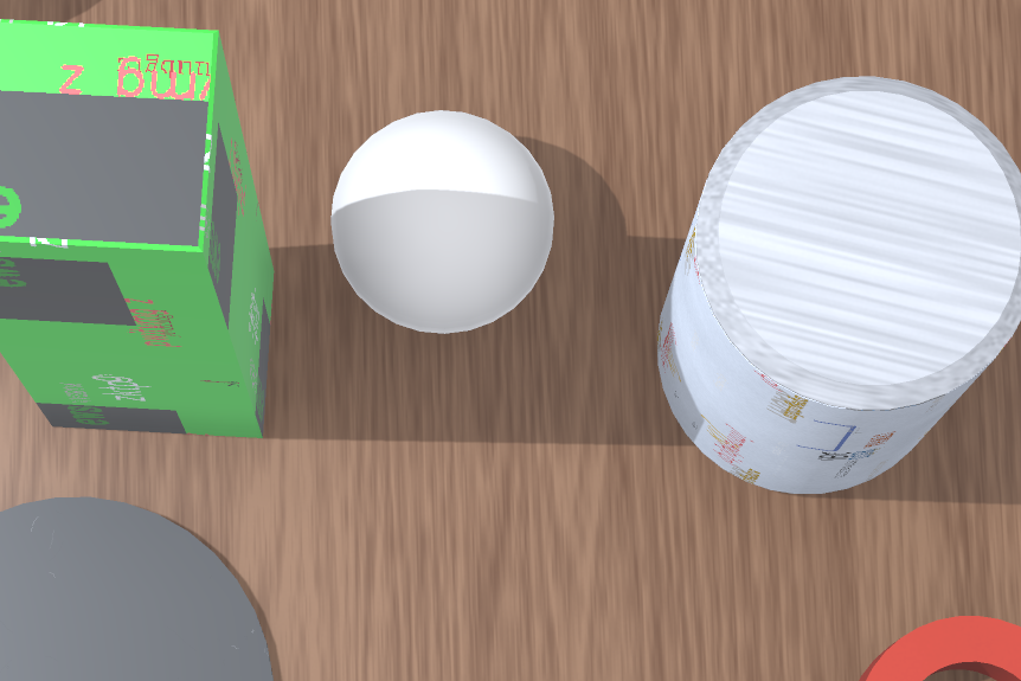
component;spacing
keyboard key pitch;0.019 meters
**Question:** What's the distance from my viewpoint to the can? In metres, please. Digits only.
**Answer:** 0.629

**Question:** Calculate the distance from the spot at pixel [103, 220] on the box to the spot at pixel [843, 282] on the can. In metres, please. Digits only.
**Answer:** 0.155

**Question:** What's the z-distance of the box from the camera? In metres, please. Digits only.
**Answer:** 0.554

